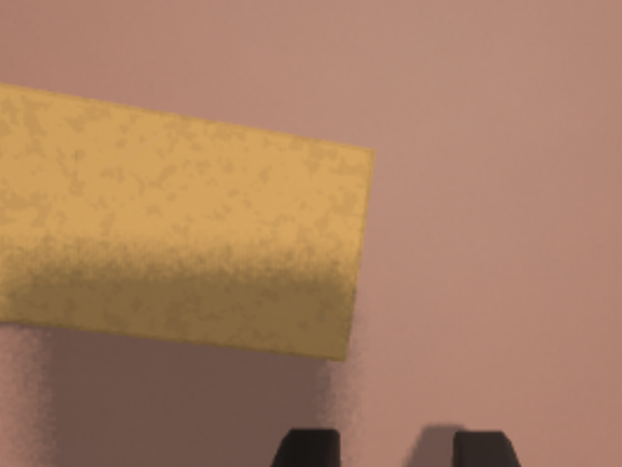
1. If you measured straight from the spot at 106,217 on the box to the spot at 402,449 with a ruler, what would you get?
approx. 7.4 cm
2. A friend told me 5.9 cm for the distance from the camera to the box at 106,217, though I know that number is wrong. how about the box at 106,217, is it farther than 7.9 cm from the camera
yes
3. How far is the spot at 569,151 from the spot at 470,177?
approx. 2.2 cm
